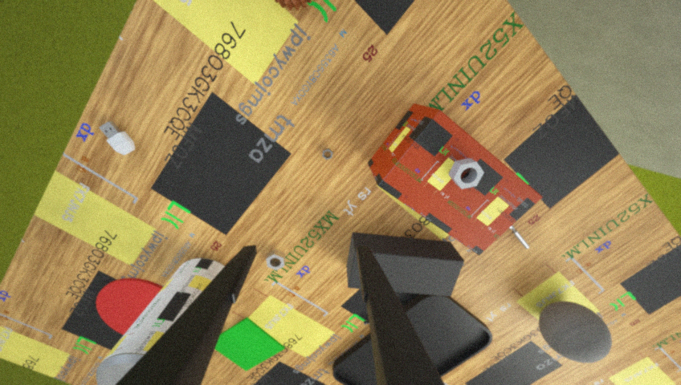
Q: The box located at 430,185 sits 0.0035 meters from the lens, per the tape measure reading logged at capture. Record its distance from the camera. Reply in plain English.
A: That 0.0035 meters doesn't fit this picture. I'd estimate 0.205 meters.
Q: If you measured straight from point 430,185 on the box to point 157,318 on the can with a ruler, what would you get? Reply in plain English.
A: approx 0.251 meters
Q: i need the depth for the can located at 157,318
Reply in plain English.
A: Somewhere near 0.221 meters.
